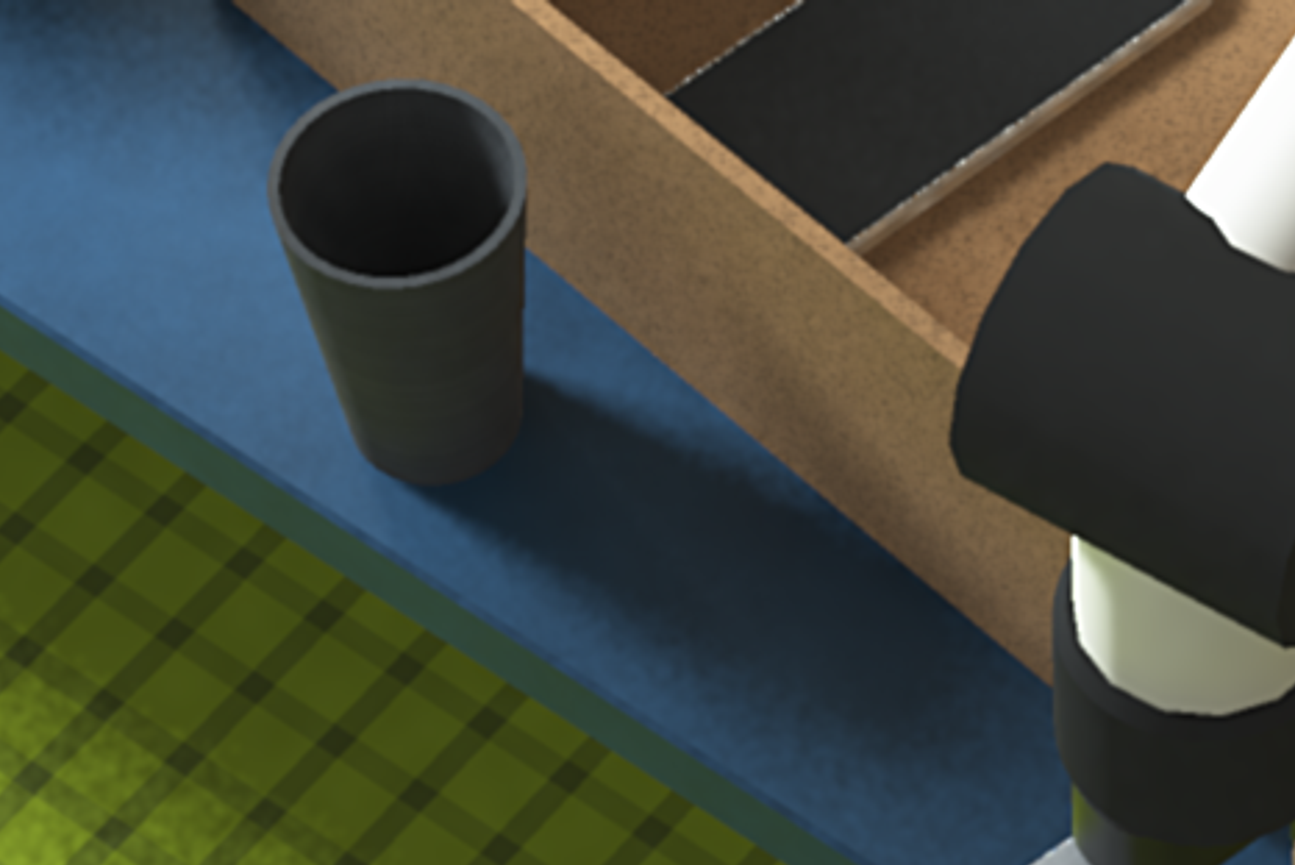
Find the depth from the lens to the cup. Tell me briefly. The cup is at a depth of 1.89 metres.
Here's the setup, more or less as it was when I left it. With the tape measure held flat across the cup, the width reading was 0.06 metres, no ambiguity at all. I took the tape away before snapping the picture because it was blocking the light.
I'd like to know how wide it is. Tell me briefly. The cup measures 0.06 metres across.
